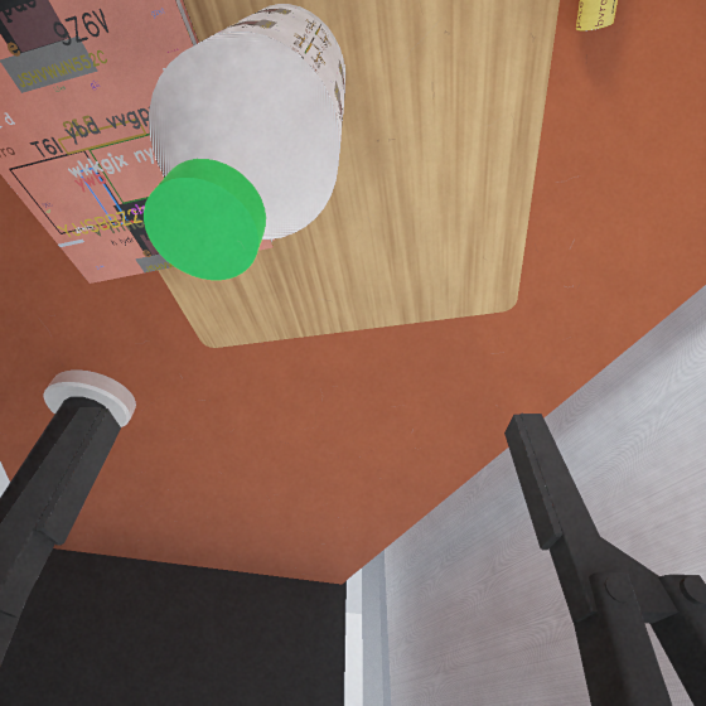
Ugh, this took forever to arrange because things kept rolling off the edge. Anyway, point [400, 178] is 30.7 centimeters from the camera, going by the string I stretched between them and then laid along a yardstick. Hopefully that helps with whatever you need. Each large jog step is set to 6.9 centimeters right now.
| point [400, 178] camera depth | 30.7 centimeters. |
